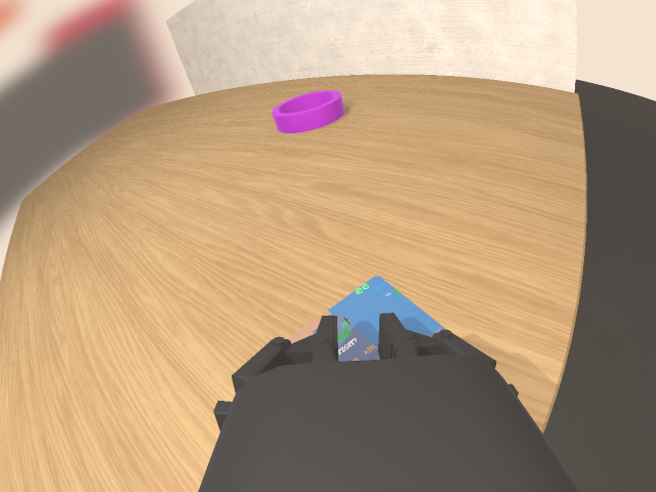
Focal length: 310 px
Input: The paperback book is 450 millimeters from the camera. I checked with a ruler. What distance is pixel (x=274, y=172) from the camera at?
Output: Depth: 301 millimeters.
